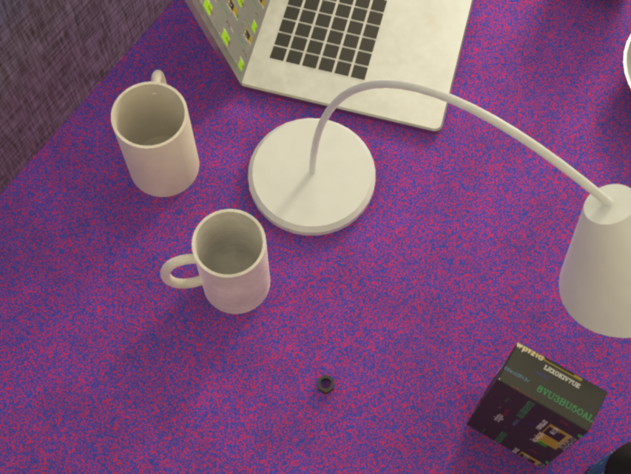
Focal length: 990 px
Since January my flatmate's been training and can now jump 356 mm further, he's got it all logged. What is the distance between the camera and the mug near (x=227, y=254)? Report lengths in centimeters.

103.7

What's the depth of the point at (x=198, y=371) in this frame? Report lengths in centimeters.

99.2

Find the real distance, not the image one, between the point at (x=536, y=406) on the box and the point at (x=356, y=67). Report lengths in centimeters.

47.1

